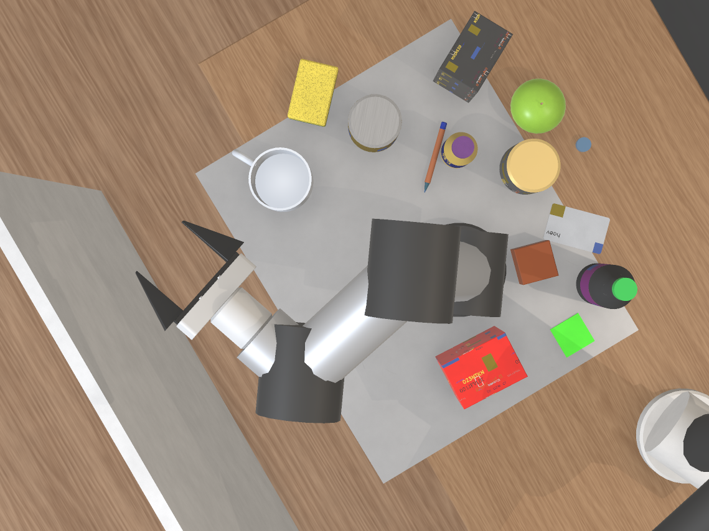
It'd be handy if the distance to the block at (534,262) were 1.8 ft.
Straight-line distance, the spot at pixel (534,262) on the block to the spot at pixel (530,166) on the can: 0.5 ft.
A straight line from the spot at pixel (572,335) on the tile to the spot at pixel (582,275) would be 0.3 ft long.
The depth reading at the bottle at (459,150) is 6.8 ft.
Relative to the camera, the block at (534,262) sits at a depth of 7 ft.
